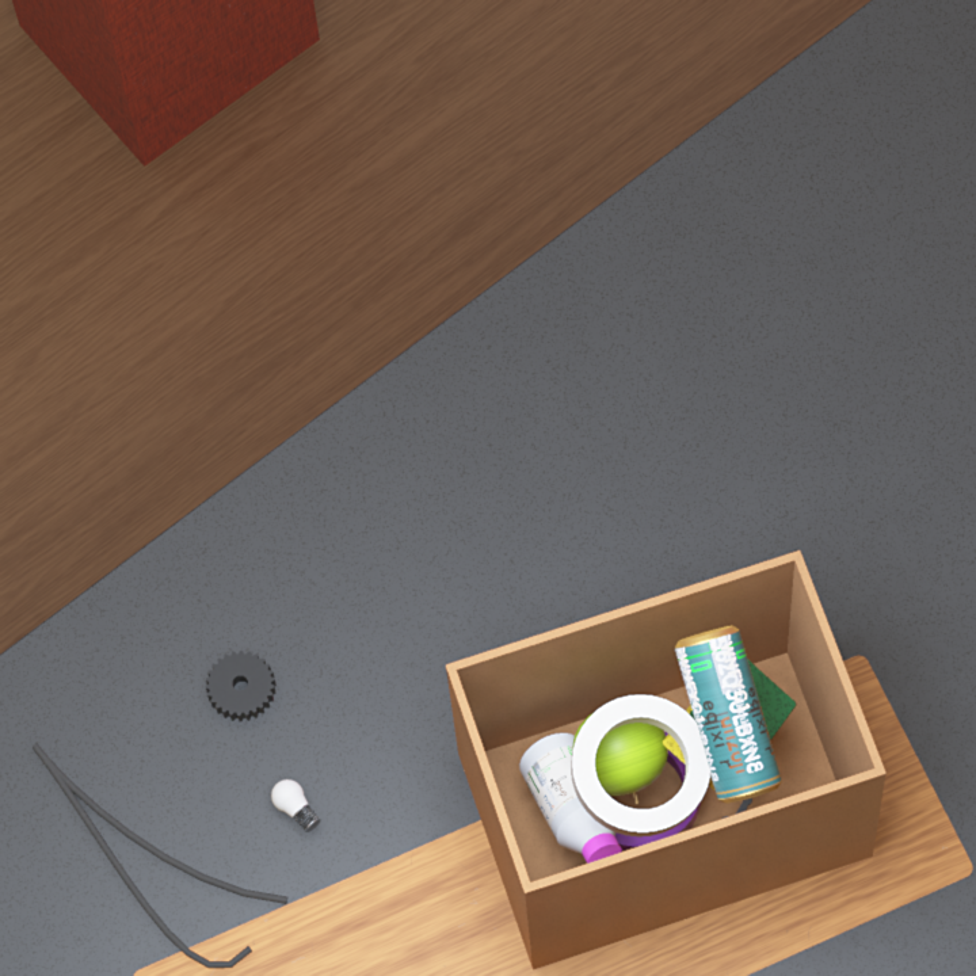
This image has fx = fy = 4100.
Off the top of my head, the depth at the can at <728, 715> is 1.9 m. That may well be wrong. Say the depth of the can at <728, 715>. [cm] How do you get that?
Physical size: about 5.1 cm
Endpoints: (697, 723), (759, 706)
Apparent size = sqrt((759 - 697)^2 + (723 - 706)^2) = 64 px
Distance = focal length * physical size / apparent size = 4100 * 5.1 / 64 = 326.7 cm
